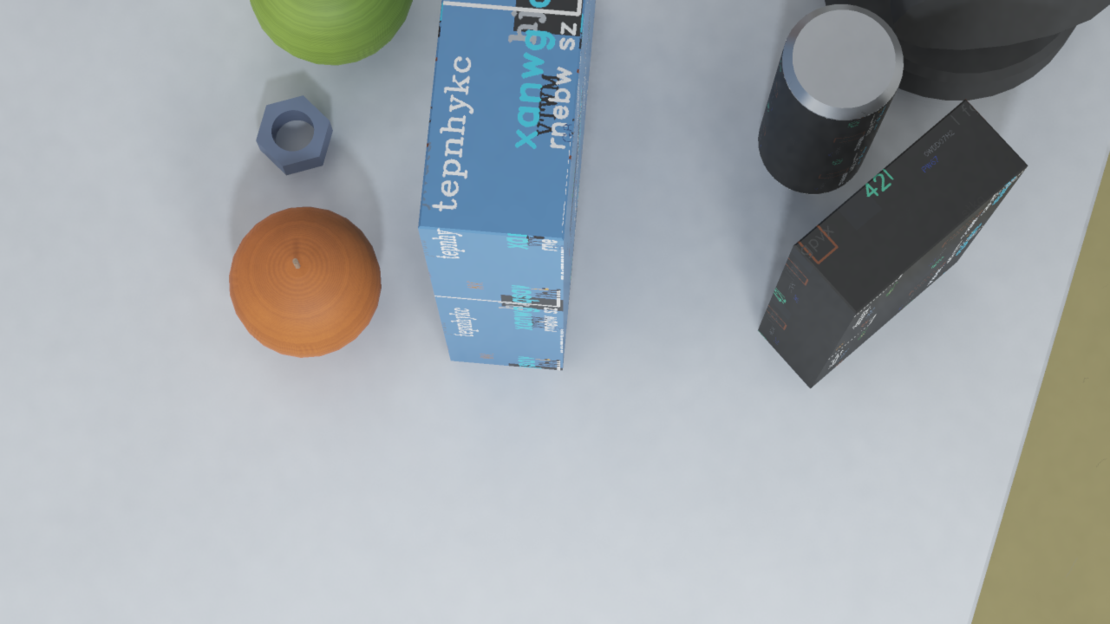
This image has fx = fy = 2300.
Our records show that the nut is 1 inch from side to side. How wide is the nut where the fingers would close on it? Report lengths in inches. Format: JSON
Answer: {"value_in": 1}
